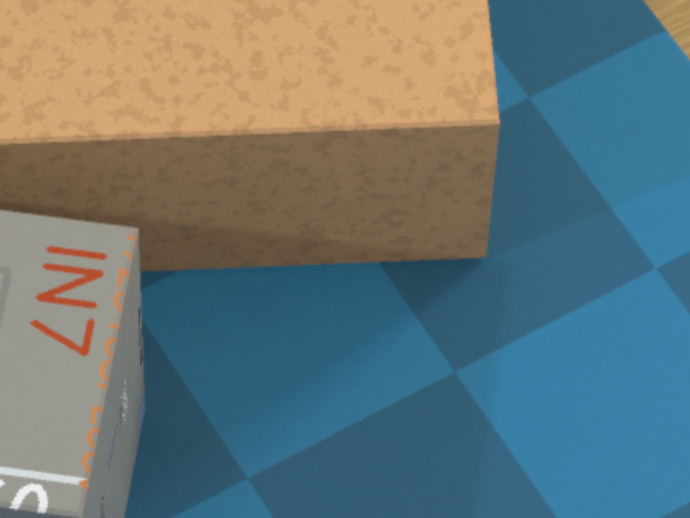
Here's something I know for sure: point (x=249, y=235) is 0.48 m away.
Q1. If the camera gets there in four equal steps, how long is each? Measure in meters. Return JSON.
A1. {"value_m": 0.12}

